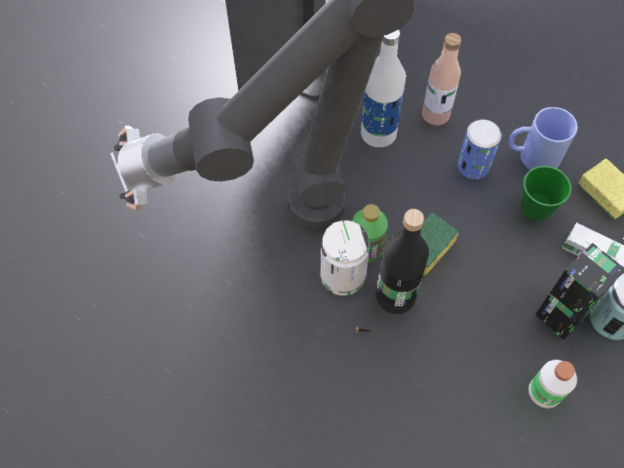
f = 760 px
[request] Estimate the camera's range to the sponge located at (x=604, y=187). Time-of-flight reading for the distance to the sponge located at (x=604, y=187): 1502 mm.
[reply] 1502 mm
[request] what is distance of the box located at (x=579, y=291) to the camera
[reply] 1252 mm
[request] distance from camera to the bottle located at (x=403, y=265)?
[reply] 1250 mm
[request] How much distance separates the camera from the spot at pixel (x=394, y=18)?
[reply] 1035 mm
